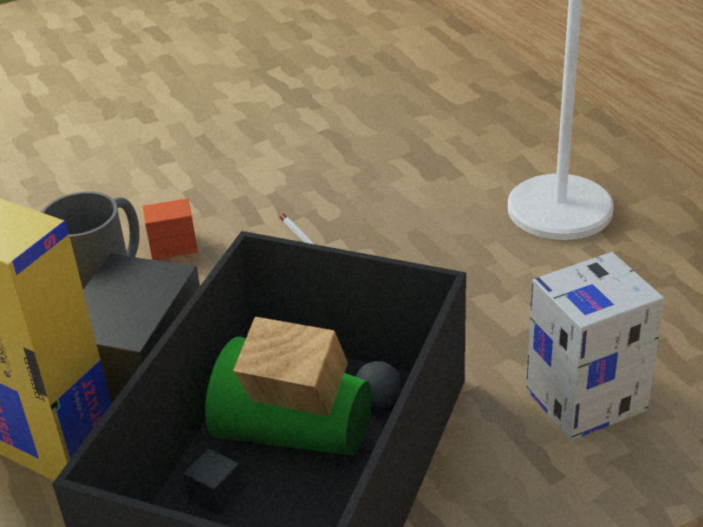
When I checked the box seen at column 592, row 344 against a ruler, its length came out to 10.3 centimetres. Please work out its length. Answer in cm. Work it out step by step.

Actual size = 10.3 cm (as stated)
So the length is 10.3 cm.
